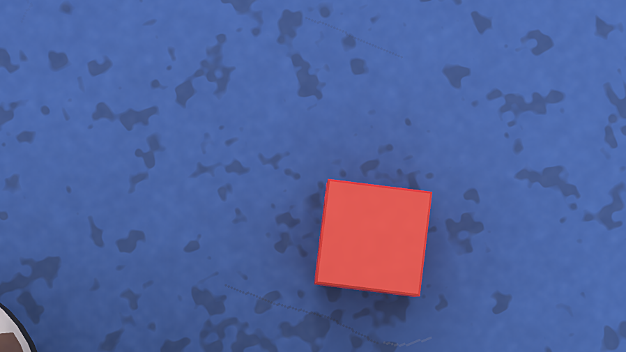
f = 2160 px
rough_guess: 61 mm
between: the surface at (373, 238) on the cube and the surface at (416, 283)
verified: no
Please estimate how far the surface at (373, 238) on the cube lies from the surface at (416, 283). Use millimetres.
17 mm
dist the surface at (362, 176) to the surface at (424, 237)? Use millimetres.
38 mm
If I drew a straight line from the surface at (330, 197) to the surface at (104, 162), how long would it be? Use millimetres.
72 mm
